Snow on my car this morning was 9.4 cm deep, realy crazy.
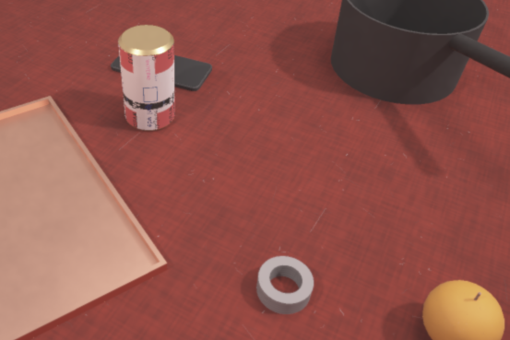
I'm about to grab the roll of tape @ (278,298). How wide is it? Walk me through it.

Distance ≈ 50.4 cm
Edge pixels: (258, 278), (311, 291)
Apparent span = √((311 - 258)² + (291 - 278)²) = 55 px
Focal length ≈ 530 px
True span = distance × apparent span / focal length = 50.4 × 55 / 530 = 5.2 cm
